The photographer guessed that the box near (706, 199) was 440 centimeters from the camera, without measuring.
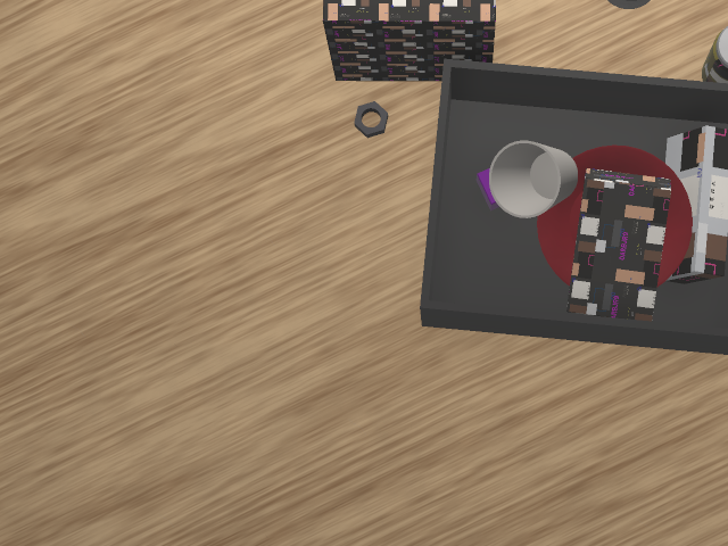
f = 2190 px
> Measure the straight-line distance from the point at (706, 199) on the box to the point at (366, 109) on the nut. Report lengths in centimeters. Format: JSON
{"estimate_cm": 44}
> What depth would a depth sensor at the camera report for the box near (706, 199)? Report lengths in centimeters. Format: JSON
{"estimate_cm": 263}
